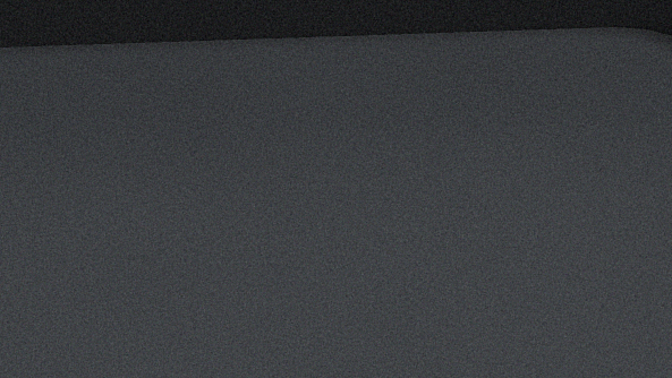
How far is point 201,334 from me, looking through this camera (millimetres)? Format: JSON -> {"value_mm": 299}
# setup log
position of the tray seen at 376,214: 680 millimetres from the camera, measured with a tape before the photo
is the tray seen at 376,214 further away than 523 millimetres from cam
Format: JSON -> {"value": true}
